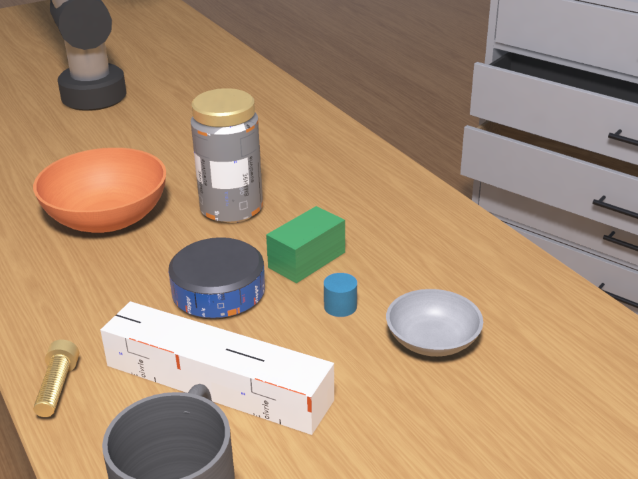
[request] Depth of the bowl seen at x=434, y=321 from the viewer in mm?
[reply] 758 mm
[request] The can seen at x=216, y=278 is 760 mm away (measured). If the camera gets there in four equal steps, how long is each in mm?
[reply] 190 mm
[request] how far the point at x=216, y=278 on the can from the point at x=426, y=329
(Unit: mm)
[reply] 185 mm
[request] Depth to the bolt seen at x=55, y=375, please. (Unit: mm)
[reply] 684 mm
